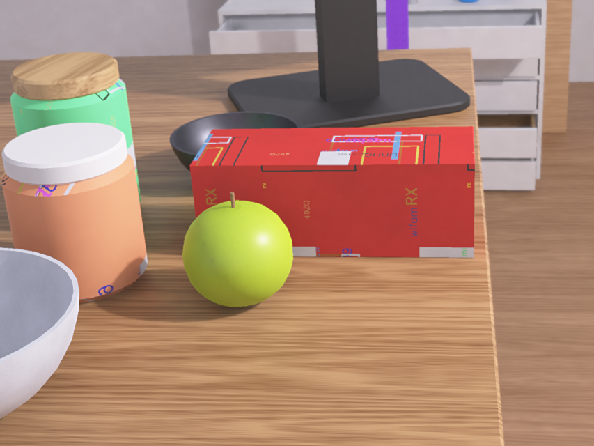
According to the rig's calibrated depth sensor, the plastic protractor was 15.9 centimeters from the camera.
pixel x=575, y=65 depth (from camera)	345.3 centimeters.
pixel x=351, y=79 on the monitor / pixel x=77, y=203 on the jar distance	42.2 centimeters.
